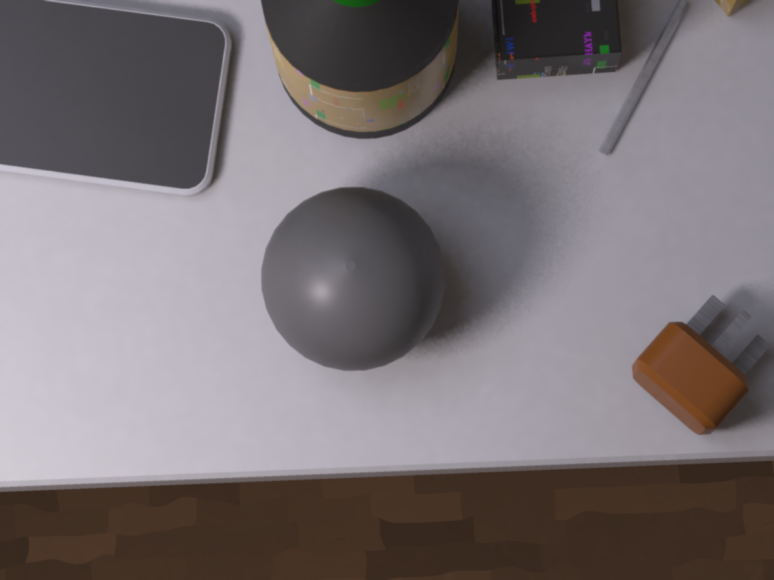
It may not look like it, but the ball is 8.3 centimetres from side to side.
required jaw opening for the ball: 8.3 centimetres.
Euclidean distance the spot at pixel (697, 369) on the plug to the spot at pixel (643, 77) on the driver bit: 15.4 centimetres.
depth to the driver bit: 138.6 centimetres.
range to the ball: 129.5 centimetres.
